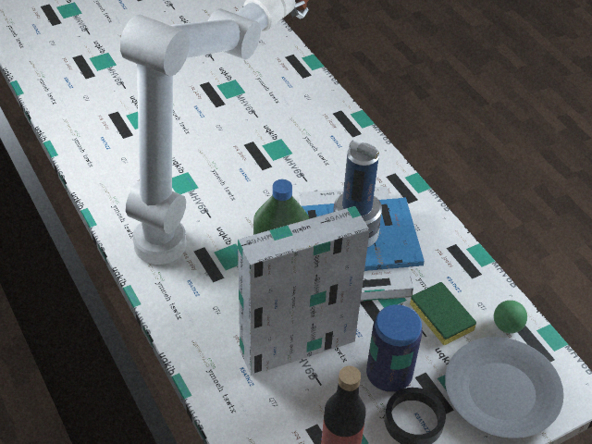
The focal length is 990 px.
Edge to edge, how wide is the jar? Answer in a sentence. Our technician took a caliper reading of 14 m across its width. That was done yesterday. About 0.07 m, going by the photo. Is 14 m a typo?
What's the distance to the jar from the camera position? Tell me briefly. Looks like 1.51 m.
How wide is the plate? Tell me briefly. Around 0.19 m across.
